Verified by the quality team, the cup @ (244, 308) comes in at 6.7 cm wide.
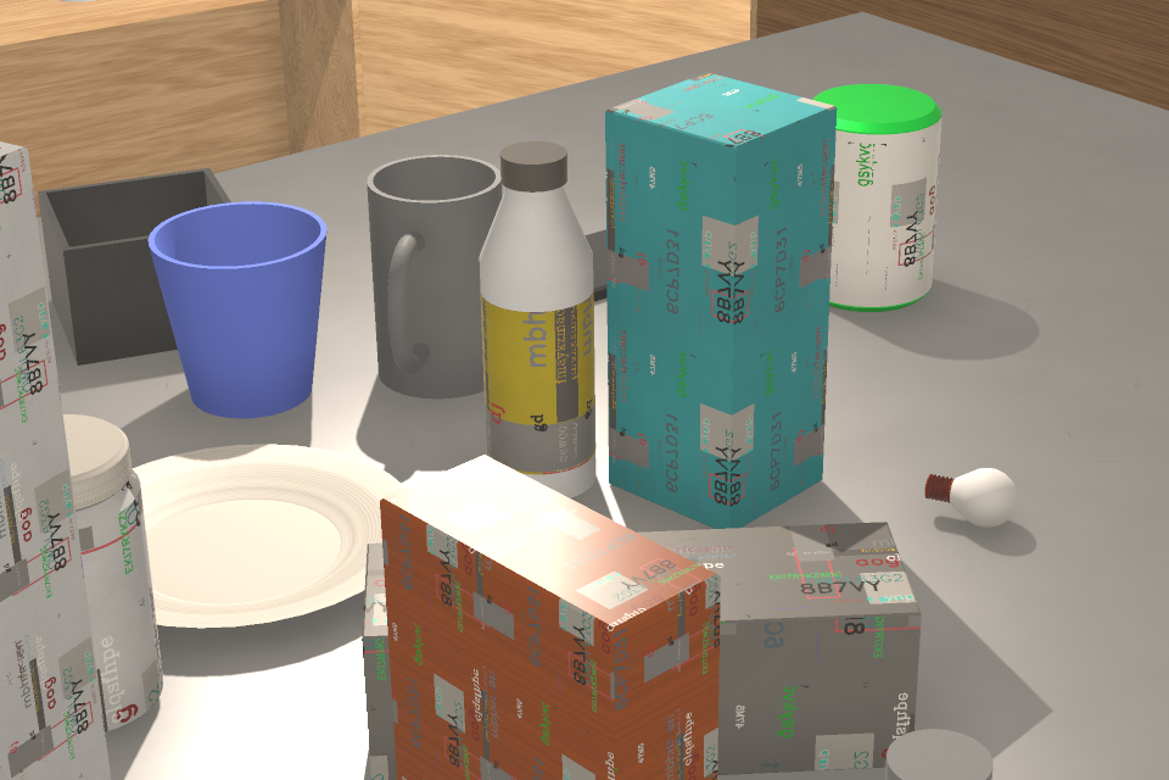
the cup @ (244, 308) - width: 6.7 cm
